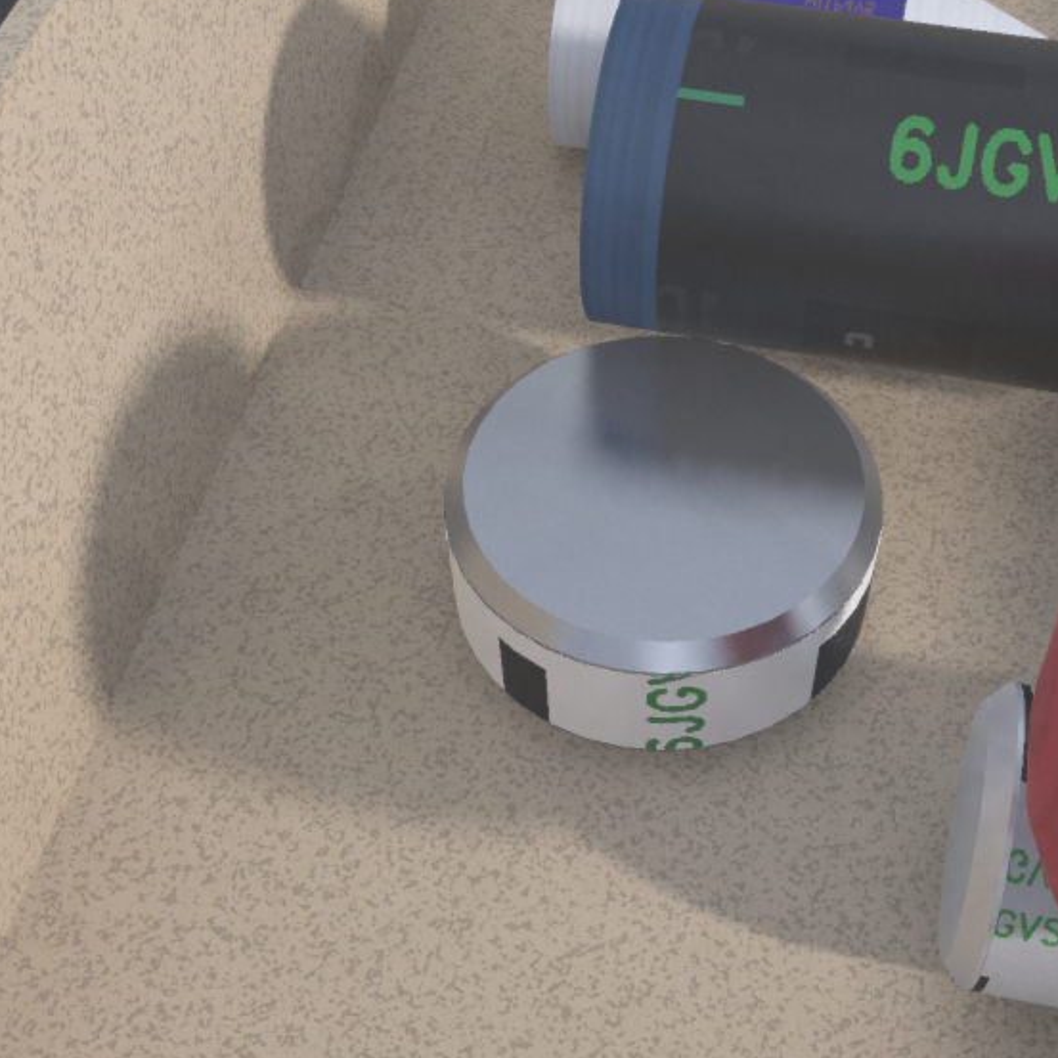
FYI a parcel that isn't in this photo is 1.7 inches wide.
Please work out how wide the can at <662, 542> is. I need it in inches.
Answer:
approximately 3.2 inches
